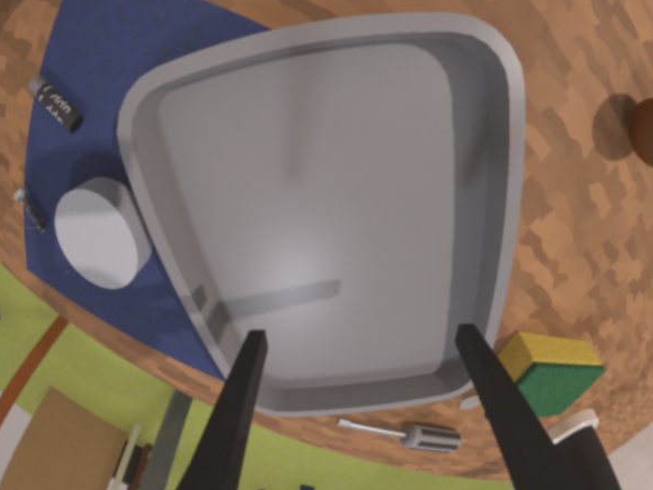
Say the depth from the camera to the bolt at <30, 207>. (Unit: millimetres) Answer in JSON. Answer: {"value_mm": 138}
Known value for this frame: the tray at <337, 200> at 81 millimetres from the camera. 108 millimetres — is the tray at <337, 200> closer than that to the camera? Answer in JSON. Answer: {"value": true}
